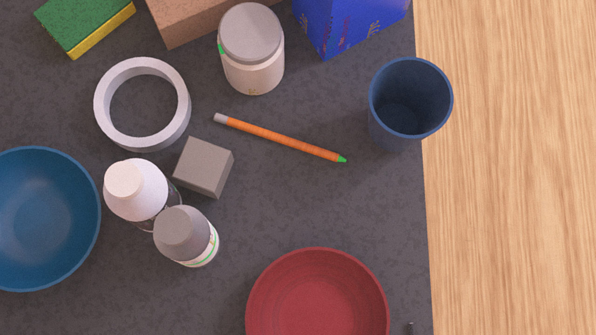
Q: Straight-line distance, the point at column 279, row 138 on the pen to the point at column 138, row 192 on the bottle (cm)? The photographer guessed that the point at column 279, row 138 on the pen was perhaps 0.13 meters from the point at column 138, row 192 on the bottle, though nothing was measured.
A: 18.7 cm
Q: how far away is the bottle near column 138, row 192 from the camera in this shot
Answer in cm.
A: 57 cm
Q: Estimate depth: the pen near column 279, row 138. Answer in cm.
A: 71.1 cm
